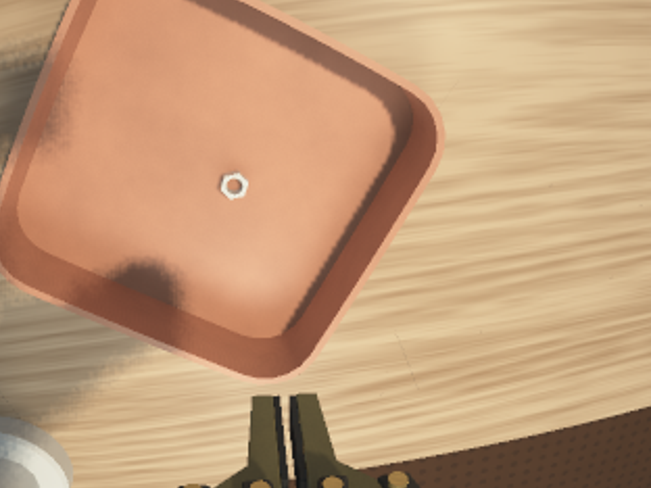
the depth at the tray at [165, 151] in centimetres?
31.5 centimetres
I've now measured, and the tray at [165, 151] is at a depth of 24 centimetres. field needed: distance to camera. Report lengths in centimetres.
24 centimetres
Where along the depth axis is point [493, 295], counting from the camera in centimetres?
29.2 centimetres
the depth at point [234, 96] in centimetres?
23.6 centimetres
